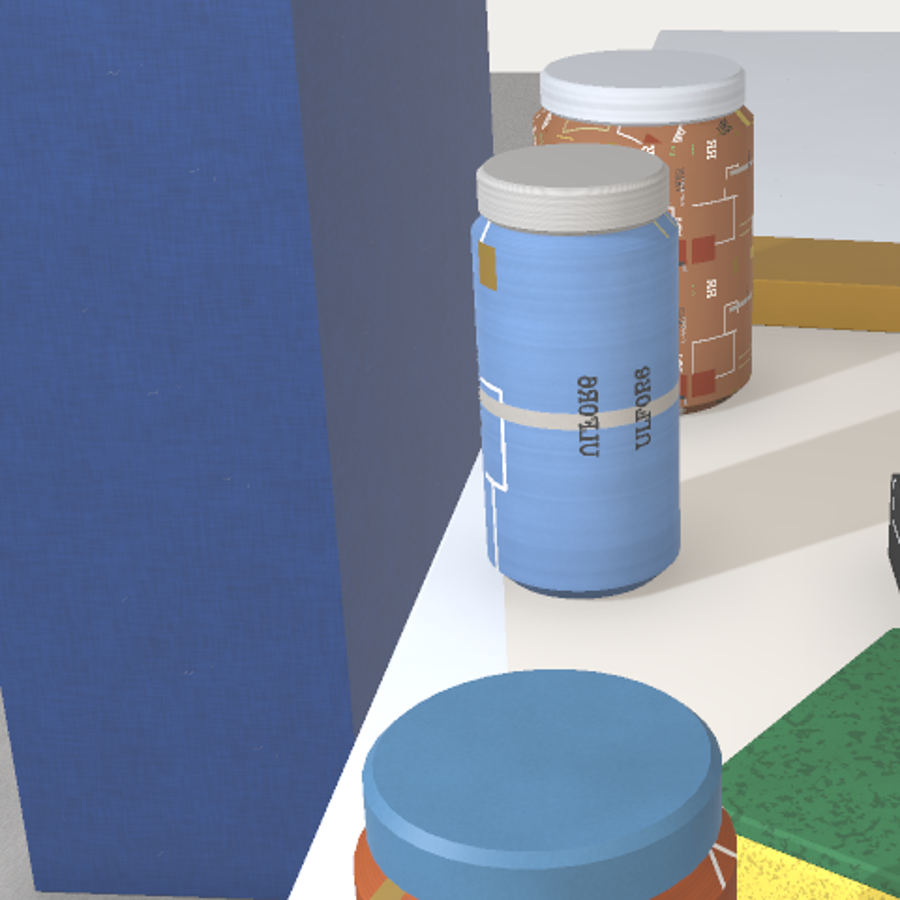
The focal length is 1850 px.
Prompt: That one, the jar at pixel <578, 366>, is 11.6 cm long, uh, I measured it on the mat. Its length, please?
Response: 11.6 cm

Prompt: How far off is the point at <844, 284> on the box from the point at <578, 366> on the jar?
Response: 23.6 cm

